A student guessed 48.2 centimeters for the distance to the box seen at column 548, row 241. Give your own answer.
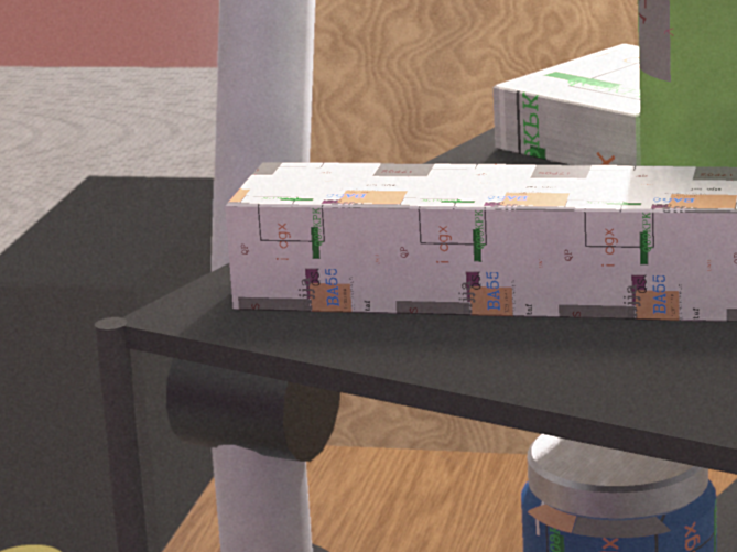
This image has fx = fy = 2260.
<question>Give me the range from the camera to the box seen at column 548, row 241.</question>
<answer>About 71.4 centimeters from the camera.</answer>
